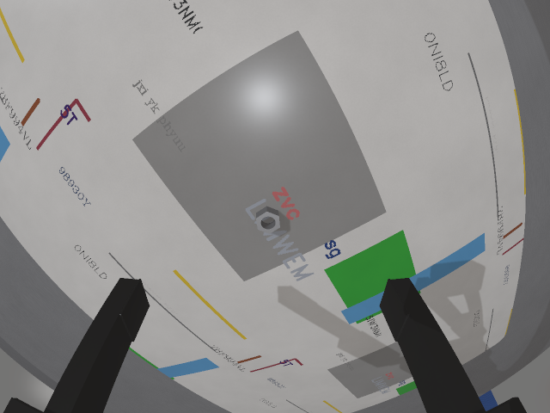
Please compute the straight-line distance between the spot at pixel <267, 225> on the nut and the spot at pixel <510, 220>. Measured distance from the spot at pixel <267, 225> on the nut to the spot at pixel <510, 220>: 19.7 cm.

19.7 cm.

